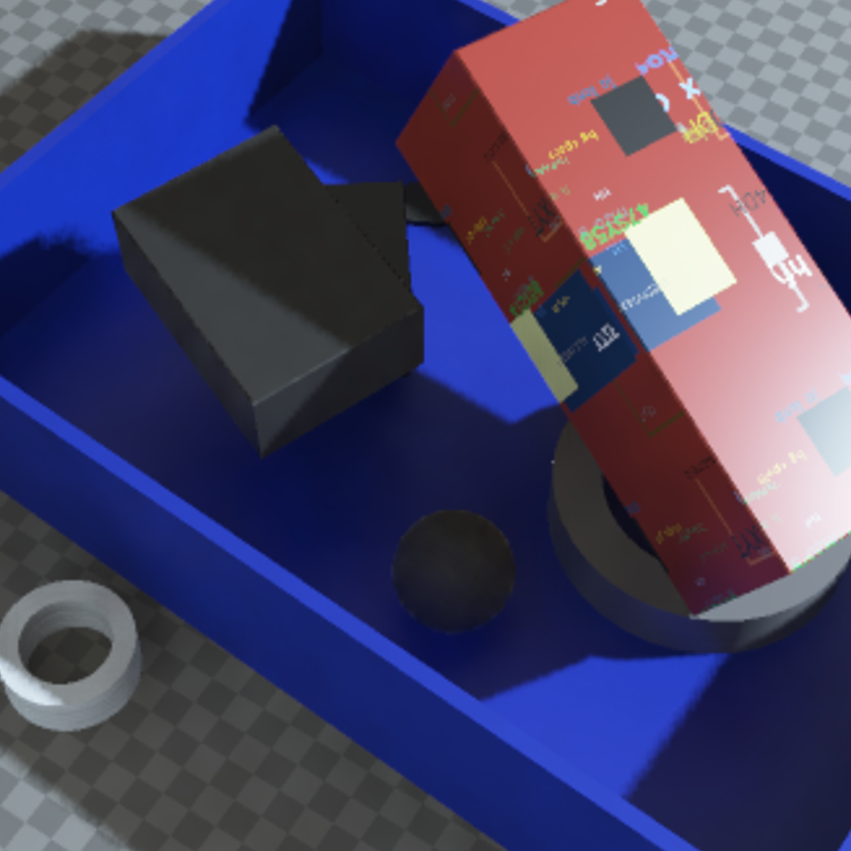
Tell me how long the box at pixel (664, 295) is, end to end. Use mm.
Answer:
I'd put the box at pixel (664, 295) at 194 mm.
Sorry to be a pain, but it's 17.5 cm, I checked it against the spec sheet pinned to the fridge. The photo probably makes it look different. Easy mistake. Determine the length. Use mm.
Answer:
It's 175 mm, as stated.
